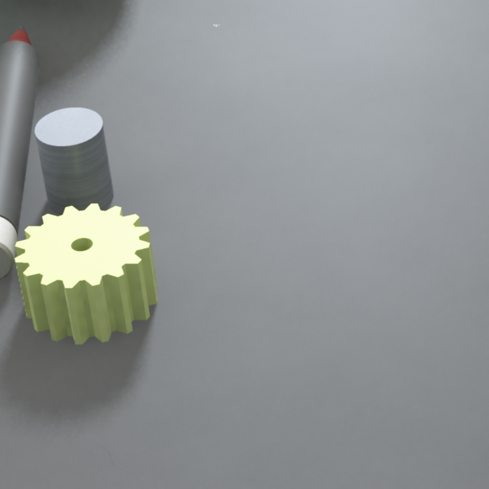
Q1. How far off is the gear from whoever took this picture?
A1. 53.4 cm.

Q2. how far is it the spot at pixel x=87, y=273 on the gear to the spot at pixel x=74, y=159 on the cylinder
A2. 6 cm.

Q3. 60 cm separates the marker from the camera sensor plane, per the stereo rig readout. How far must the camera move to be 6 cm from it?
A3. 54 cm.

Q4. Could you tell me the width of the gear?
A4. 4.2 cm.

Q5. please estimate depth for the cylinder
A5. 58.4 cm.

